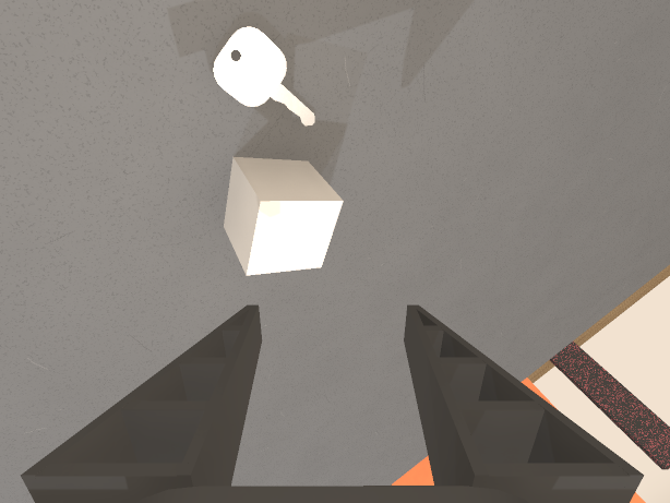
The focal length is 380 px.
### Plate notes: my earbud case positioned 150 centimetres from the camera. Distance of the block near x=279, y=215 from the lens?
16 centimetres

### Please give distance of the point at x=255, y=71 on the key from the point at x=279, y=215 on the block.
5.9 centimetres

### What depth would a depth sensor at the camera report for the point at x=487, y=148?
25.6 centimetres

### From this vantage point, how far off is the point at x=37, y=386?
20.7 centimetres

